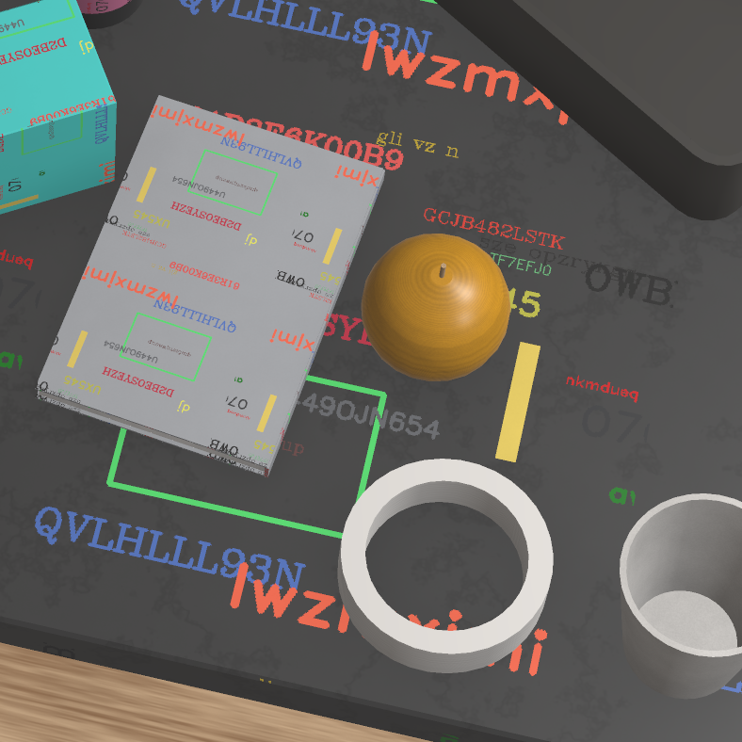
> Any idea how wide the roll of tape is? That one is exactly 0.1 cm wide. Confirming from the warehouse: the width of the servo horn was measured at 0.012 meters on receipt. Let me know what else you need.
I think there's been a mix-up: it looks like 0.1 meters, not 0.1 cm.
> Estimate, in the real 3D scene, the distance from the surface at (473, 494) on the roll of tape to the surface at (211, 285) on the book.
0.17 meters or so.
